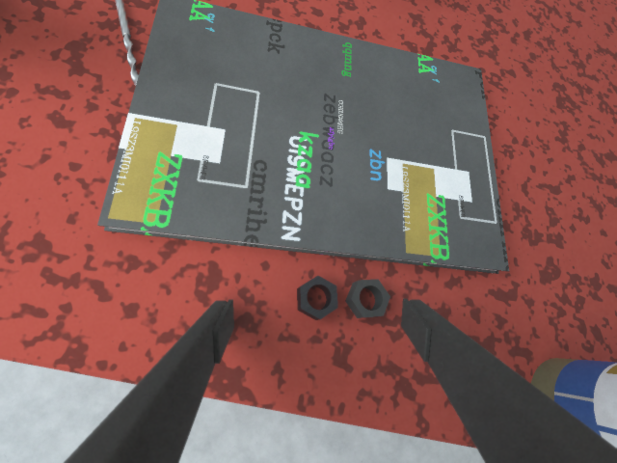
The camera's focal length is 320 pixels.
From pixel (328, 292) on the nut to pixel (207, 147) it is 4 in.
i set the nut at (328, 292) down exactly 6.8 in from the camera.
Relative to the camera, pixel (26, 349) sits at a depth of 5.6 in.
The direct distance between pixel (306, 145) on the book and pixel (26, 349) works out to 6.6 in.
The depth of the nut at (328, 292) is 6.8 in.
